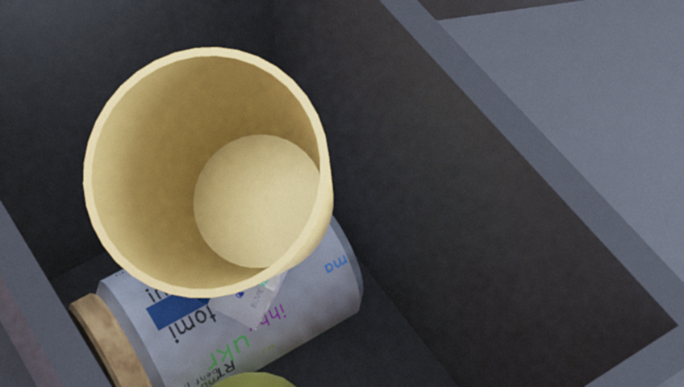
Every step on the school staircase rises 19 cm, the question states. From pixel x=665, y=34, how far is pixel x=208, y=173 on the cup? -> 39.2 cm.
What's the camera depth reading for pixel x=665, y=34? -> 78.3 cm.
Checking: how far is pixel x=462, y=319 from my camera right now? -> 58.4 cm.
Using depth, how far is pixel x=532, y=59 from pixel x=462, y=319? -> 24.6 cm.
